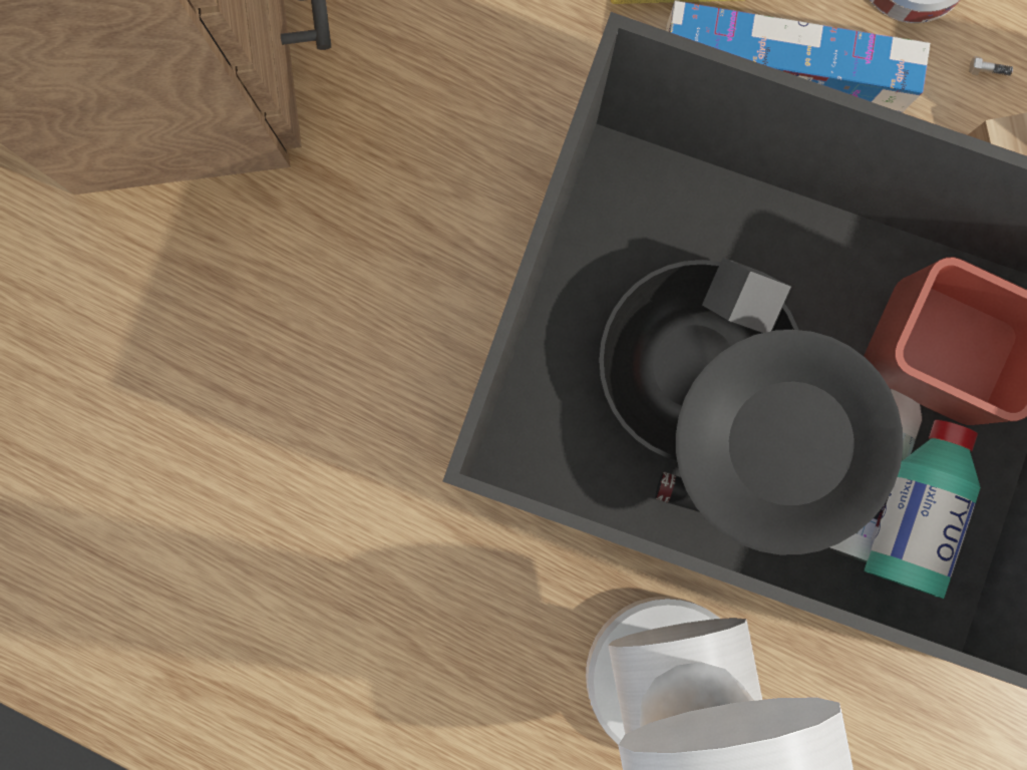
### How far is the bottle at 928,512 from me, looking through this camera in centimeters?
94 centimeters

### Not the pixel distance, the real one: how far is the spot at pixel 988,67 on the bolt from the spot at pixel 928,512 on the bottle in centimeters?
35 centimeters

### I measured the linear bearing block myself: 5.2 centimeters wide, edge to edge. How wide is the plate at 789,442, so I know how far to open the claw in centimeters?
15 centimeters

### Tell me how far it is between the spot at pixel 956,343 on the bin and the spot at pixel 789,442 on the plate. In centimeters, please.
16 centimeters

